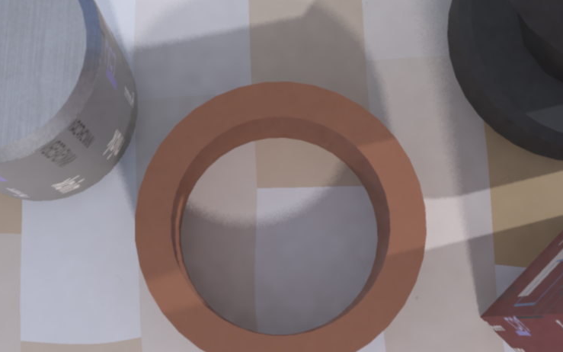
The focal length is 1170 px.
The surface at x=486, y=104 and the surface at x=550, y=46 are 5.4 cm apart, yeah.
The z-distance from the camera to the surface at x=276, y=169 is 62.2 cm.
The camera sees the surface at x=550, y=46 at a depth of 55.2 cm.
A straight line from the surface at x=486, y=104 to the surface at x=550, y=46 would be 5.4 cm long.
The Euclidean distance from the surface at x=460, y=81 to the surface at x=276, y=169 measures 10.7 cm.
